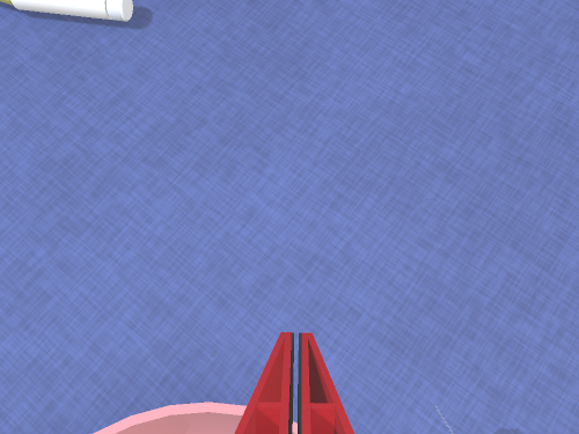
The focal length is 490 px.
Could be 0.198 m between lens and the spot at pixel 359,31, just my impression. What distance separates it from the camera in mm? 259 mm
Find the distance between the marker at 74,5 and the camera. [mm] 257 mm
